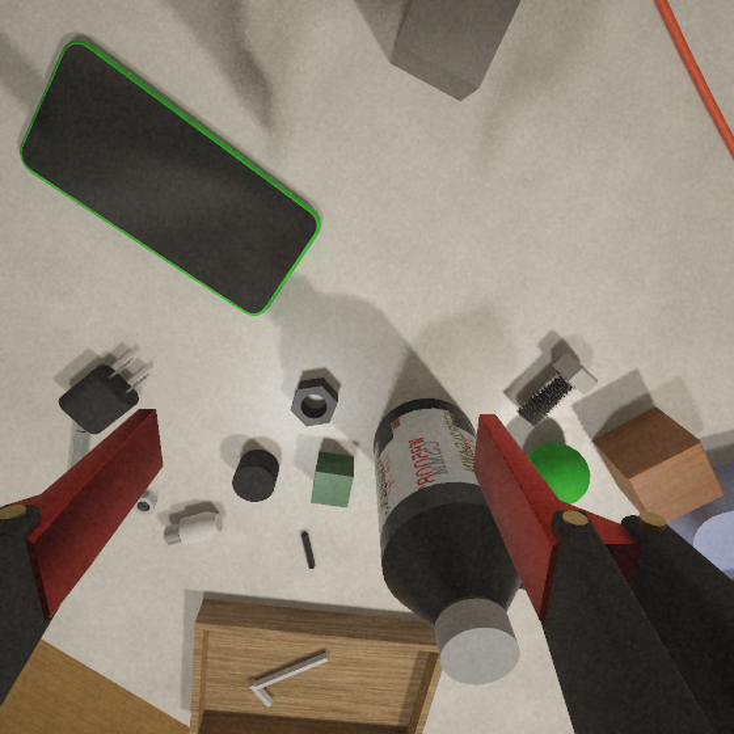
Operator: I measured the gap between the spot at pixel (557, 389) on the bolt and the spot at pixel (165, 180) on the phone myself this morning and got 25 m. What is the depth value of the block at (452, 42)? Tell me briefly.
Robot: That's 20.5 centimetres.
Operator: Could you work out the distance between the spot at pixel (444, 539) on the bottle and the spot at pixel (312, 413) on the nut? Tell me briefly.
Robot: ~12.9 centimetres
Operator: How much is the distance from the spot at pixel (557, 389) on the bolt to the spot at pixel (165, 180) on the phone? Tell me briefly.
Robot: Roughly 25 centimetres. The 25 m figure must have the wrong number or unit.
